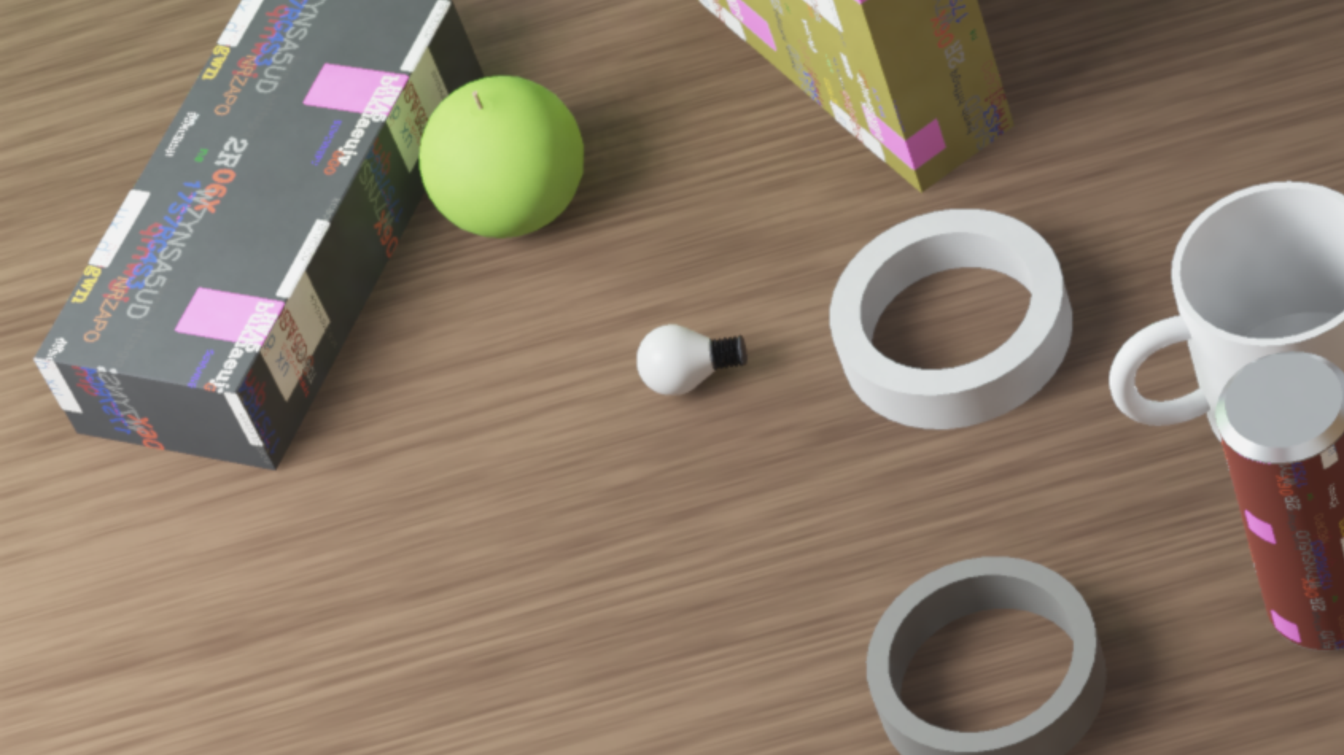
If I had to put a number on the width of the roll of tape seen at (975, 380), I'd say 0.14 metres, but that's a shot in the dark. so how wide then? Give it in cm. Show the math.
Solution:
Distance ≈ 187.1 cm
Opposite edges: (839, 352), (1063, 286)
Span in the image = √((1063 − 839)² + (352 − 286)²) = 234 px
Focal length ≈ 4370 px
Actual span = distance × span in the image ÷ focal length = 187.1 × 234 ÷ 4370 = 10.0 cm
